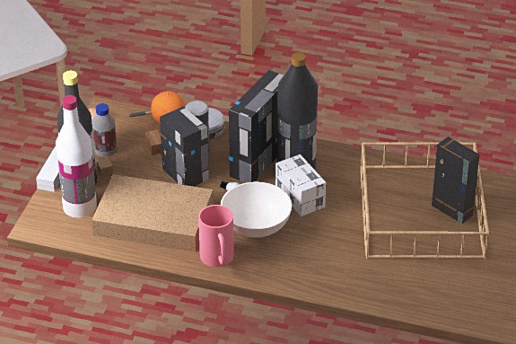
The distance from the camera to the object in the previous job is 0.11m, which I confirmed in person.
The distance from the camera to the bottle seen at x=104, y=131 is 3.72m.
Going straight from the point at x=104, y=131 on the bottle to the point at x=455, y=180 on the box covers 0.81m.
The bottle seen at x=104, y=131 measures 0.05m across.
